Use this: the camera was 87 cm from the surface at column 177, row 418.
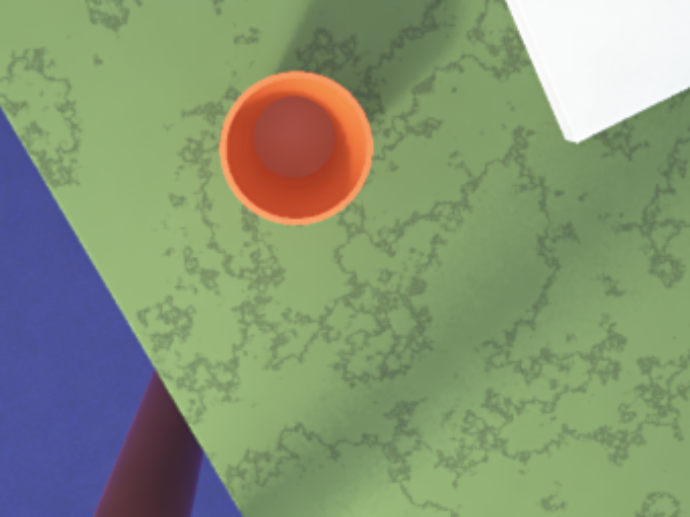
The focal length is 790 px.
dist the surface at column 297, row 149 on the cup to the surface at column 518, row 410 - 23 cm
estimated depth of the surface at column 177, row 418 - 87 cm
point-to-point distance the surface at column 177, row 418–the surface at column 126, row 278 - 41 cm
